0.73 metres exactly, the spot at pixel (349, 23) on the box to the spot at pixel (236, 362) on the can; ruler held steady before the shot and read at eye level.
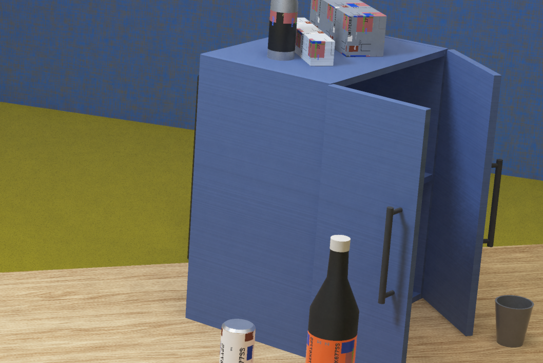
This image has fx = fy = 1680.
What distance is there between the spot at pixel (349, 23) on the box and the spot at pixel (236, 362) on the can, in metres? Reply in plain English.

It comes to 0.73 metres.

